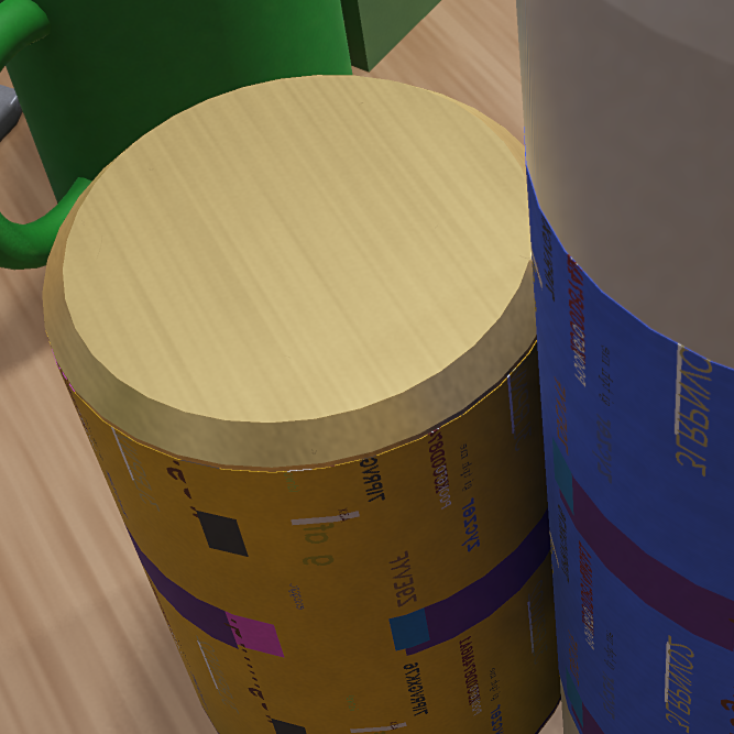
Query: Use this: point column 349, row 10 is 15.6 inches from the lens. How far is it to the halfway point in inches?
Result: 7.8 inches
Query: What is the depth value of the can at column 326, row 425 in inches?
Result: approx. 7.9 inches
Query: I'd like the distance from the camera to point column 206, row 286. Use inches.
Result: approx. 8.6 inches
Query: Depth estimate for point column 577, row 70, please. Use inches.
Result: approx. 5.4 inches
